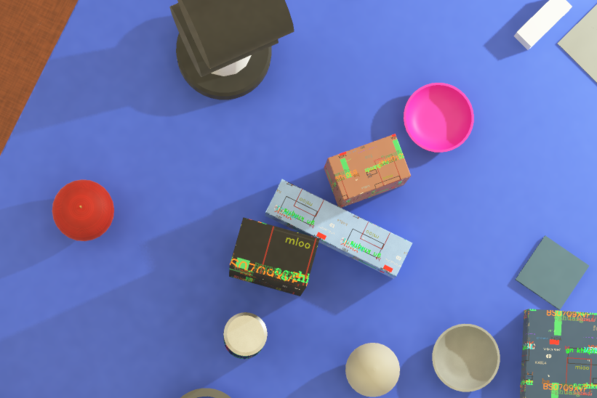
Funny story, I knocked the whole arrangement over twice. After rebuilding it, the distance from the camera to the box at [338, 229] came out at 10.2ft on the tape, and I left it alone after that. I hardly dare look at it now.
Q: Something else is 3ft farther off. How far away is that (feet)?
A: 13.2ft
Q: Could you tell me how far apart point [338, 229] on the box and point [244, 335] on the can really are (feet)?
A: 0.9ft
